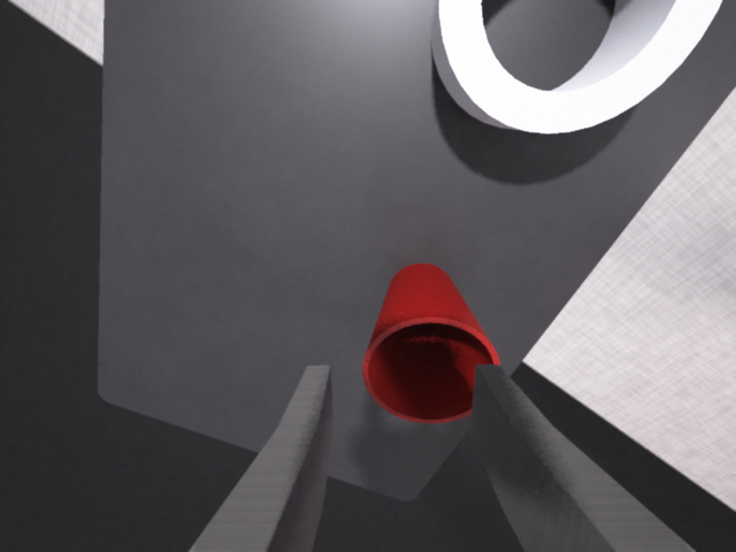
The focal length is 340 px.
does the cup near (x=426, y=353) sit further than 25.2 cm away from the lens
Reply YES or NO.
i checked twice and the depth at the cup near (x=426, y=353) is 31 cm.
YES
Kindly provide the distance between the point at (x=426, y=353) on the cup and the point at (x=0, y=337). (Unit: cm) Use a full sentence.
A straight line from the point at (x=426, y=353) on the cup to the point at (x=0, y=337) would be 238.7 cm long.
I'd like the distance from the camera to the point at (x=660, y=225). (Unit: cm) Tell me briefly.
The point at (x=660, y=225) sits 29.5 cm from the camera.
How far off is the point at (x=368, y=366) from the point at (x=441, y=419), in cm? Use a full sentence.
Measured point to point, the point at (x=441, y=419) and the point at (x=368, y=366) are 7.1 cm apart.
